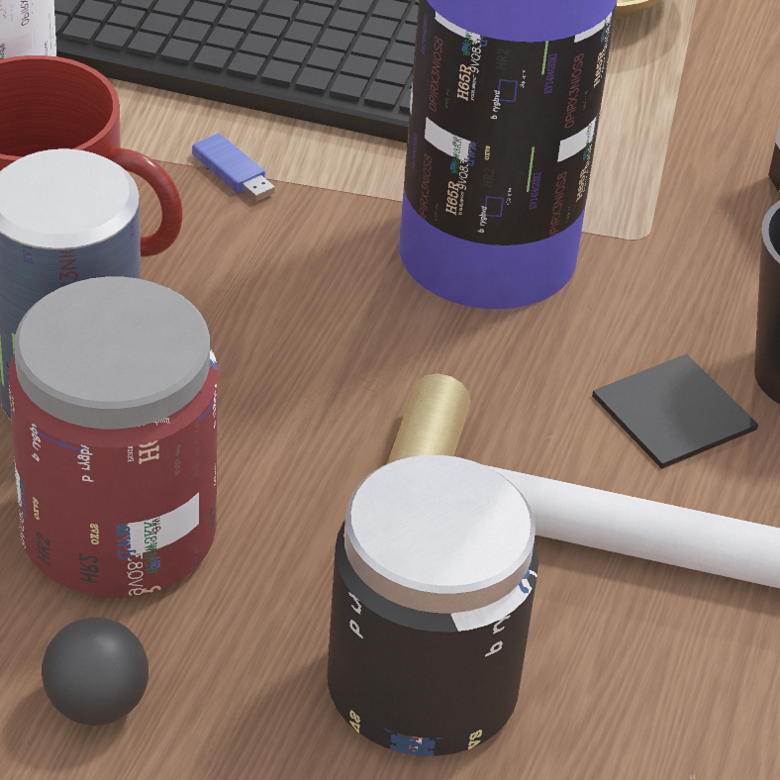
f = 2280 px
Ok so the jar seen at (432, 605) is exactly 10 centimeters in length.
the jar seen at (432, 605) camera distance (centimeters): 71
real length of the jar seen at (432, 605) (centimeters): 10
